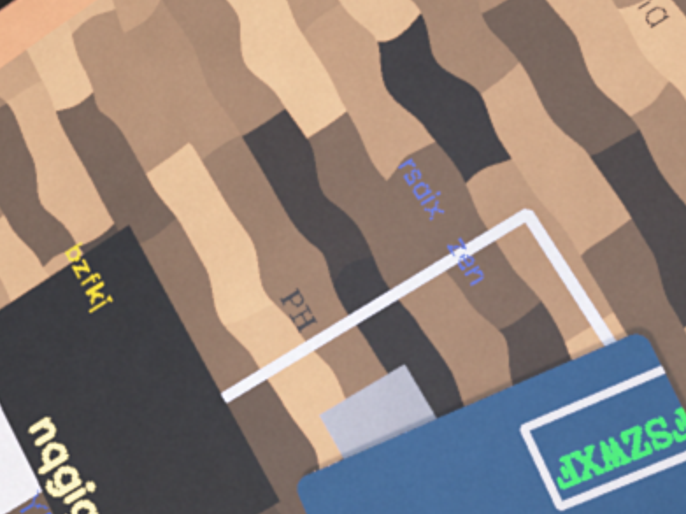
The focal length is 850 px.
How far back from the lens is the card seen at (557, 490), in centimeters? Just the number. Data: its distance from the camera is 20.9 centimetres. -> 20.9
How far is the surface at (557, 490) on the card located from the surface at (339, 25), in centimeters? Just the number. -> 13.4
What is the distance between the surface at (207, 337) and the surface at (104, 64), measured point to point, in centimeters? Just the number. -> 8.5
